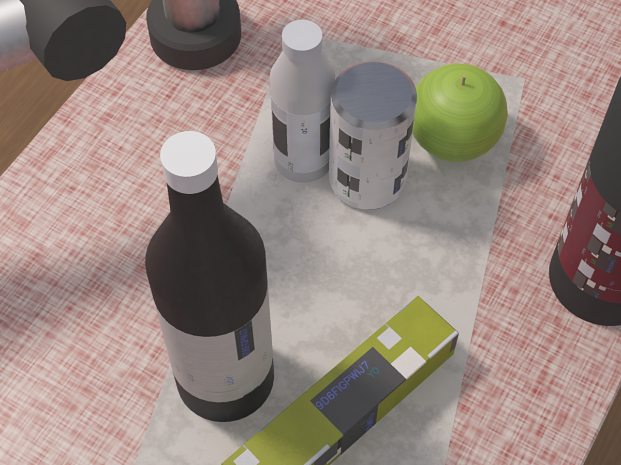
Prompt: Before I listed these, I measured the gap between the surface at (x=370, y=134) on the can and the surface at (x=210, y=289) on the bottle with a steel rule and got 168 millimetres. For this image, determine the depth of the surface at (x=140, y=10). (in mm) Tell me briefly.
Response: Depth: 1614 millimetres.

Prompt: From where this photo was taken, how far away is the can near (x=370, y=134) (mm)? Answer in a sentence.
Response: That's 622 millimetres.

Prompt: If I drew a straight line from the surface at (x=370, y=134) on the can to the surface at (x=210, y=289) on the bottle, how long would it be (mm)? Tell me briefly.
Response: 168 millimetres, as you mentioned.

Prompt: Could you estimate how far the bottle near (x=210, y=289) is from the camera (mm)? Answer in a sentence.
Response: It's 497 millimetres away.

